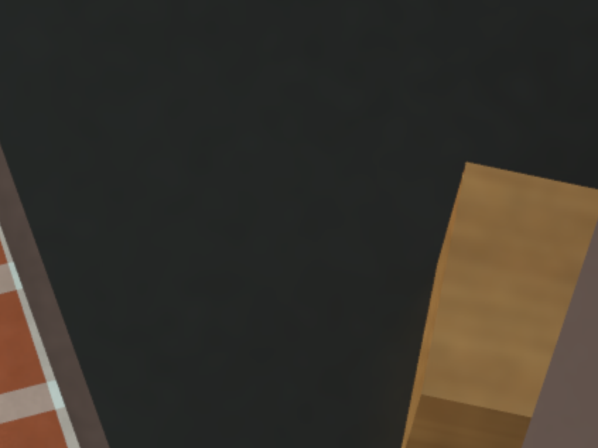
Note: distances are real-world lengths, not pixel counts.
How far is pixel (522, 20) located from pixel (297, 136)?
~33 millimetres

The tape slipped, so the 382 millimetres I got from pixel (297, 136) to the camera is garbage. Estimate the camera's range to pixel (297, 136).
~799 millimetres

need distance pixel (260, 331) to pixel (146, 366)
~15 millimetres

